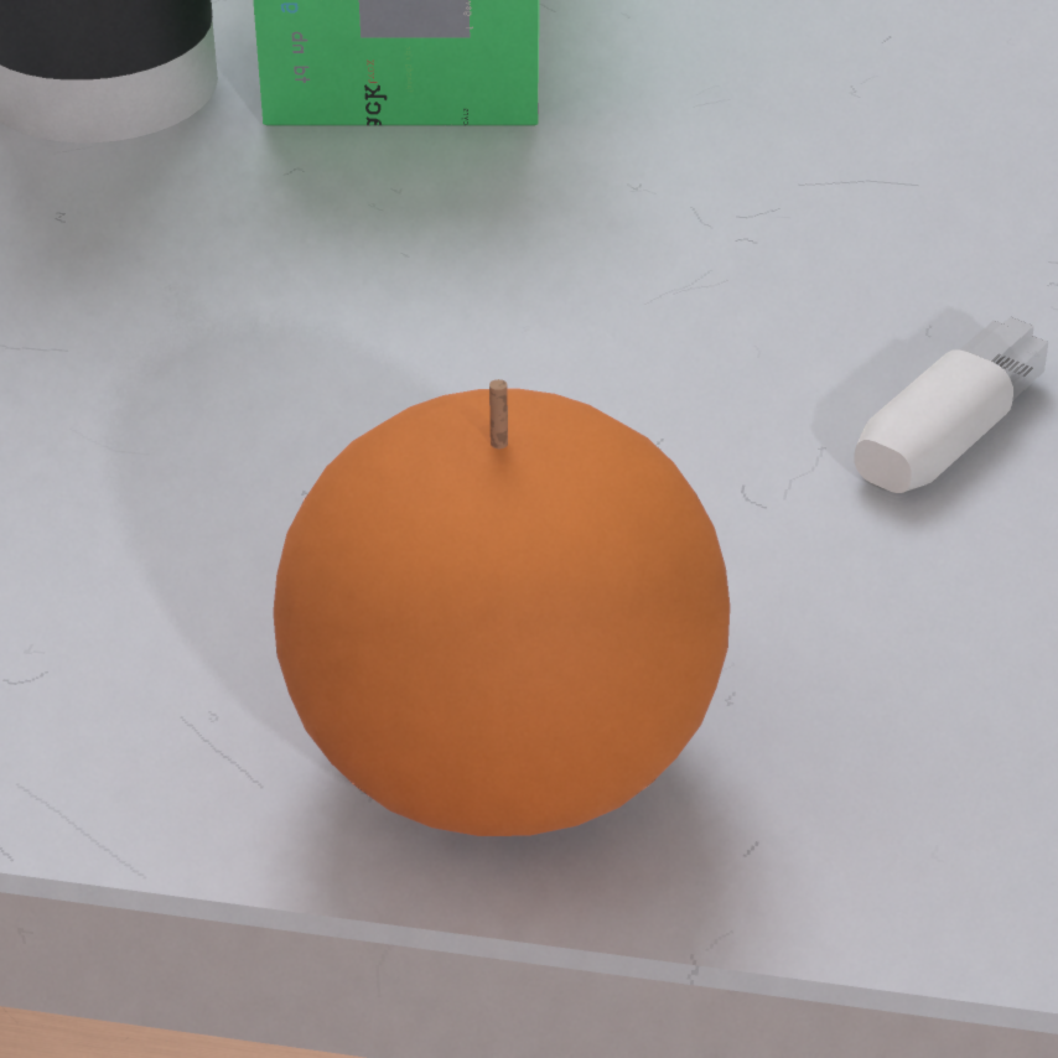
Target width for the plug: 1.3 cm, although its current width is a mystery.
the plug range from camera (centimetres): 46.3
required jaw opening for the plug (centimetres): 1.5
